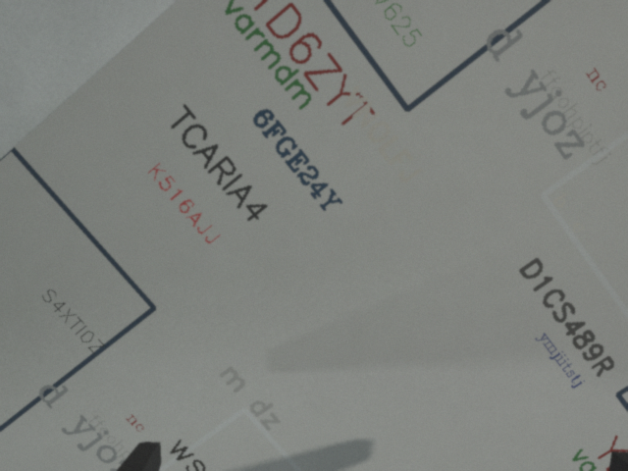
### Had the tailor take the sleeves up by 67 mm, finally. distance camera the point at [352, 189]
Seen from the camera, the point at [352, 189] lies at a depth of 133 mm.

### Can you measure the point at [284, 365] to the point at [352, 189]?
The direct distance between the point at [284, 365] and the point at [352, 189] works out to 49 mm.

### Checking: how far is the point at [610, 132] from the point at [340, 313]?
The Euclidean distance from the point at [610, 132] to the point at [340, 313] measures 77 mm.

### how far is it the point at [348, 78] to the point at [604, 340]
Going straight from the point at [348, 78] to the point at [604, 340] covers 92 mm.

